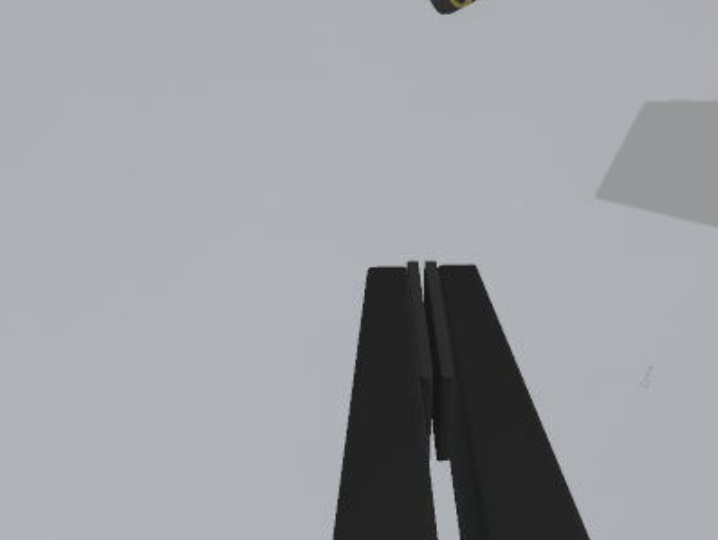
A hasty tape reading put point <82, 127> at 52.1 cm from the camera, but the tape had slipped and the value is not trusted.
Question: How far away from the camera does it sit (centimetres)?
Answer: About 19.4 cm from the camera.

